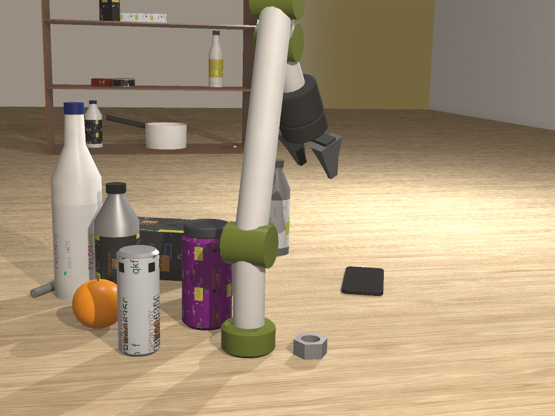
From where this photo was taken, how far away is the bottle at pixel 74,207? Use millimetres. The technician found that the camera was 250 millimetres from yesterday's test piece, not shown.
1115 millimetres or so.
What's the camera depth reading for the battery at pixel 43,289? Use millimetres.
About 1160 millimetres from the camera.
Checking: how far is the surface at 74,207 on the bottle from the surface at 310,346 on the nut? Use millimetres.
My estimate is 429 millimetres.
